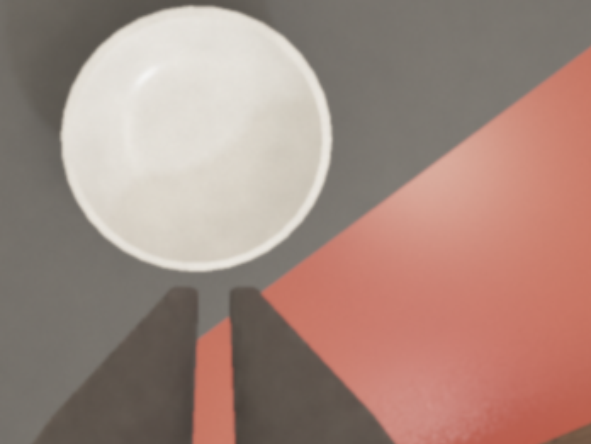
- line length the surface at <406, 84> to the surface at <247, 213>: 8 centimeters
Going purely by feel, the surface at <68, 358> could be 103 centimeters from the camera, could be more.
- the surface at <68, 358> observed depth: 30 centimeters
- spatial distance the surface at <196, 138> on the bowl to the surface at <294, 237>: 6 centimeters
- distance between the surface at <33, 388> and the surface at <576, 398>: 27 centimeters
